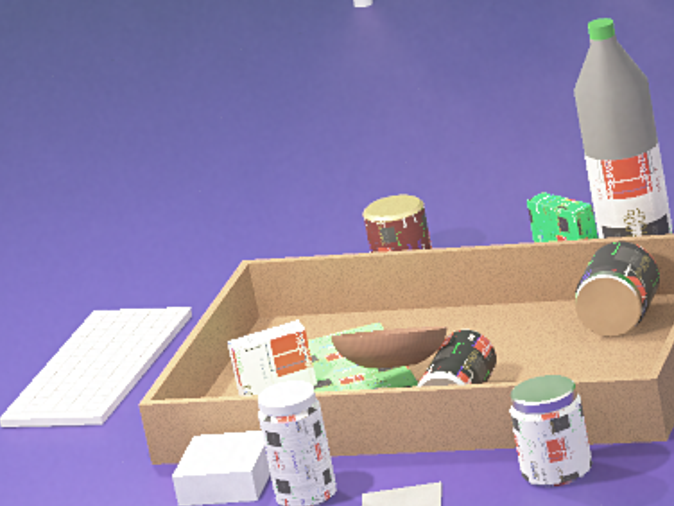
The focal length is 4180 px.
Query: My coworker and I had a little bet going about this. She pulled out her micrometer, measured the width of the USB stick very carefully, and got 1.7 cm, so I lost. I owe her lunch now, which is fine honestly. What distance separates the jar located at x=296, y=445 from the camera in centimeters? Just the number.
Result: 451
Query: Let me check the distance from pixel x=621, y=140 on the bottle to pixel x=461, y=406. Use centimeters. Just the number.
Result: 47
